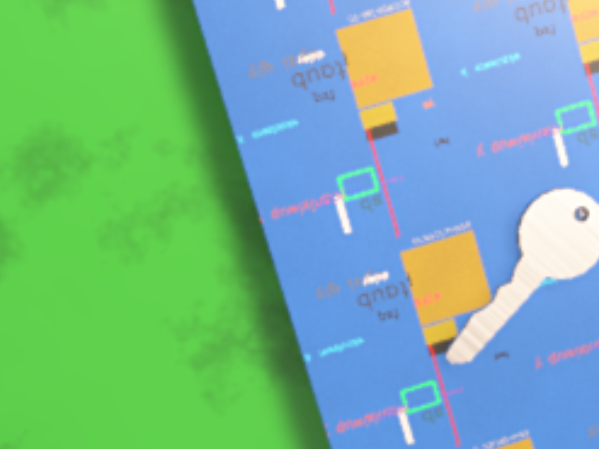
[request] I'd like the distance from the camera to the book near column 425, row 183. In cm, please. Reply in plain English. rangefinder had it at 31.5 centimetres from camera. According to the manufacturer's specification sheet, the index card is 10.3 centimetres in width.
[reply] The camera is 31.5 centimetres from the book near column 425, row 183.
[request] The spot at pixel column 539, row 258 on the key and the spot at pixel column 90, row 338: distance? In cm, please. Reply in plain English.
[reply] Straight line: 11 centimetres.
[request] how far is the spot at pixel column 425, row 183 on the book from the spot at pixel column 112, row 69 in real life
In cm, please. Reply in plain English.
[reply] 7.9 centimetres
